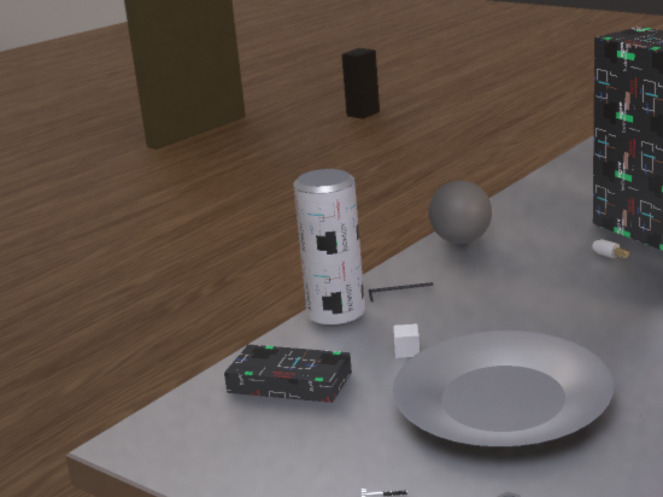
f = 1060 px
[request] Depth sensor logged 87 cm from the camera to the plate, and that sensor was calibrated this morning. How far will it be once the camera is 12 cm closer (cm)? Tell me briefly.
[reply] That would be 75 cm.
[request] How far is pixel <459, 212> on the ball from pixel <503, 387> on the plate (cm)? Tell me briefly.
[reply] Straight line: 28.9 cm.
